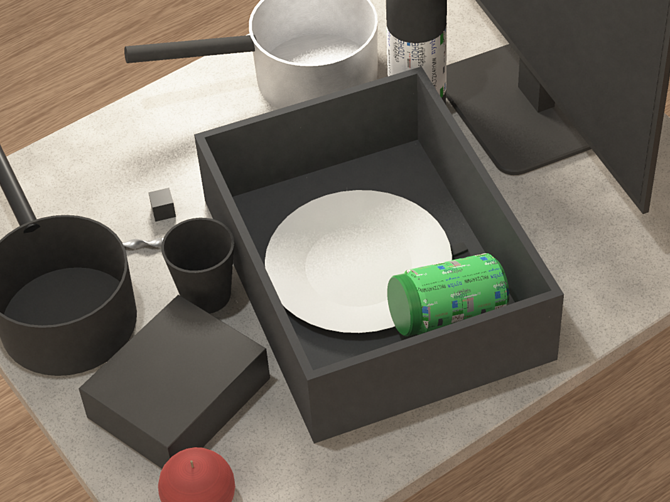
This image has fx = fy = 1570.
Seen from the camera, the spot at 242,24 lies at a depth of 323 cm.
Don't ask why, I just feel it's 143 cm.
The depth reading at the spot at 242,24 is 323 cm.
